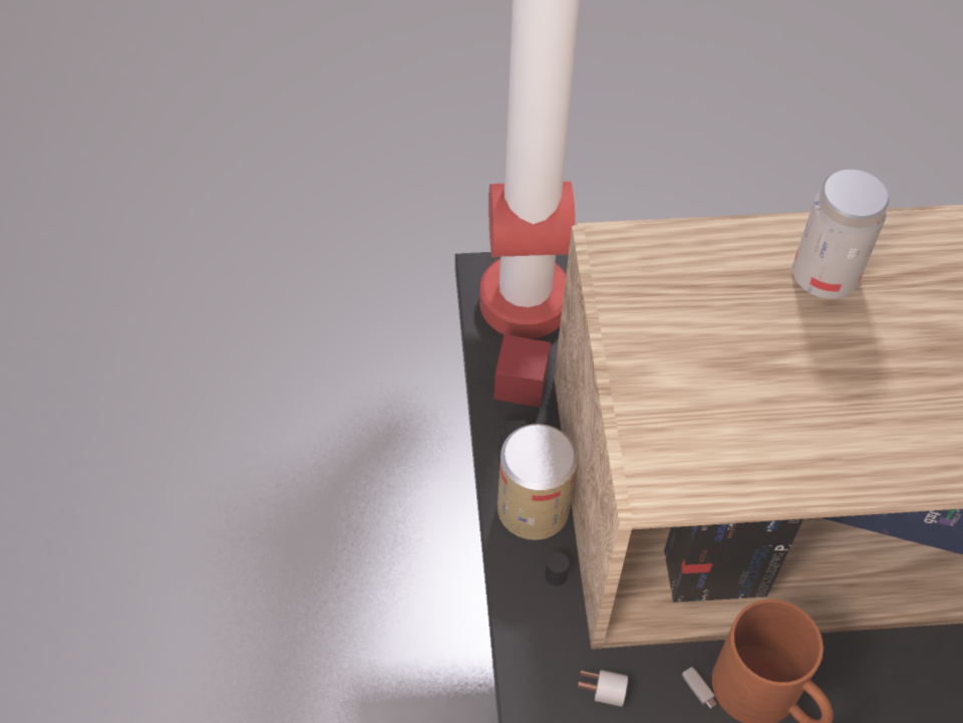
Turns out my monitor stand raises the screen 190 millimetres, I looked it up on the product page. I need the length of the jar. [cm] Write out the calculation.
Distance from the camera ≈ 115.8 cm
Edge pixels: (820, 297), (862, 172)
Size in the image = √((862 - 820)² + (297 - 172)²) = 132 px
Focal length ≈ 1310 px
Actual size = distance from the camera × size in the image / focal length = 115.8 × 132 / 1310 = 11.7 cm
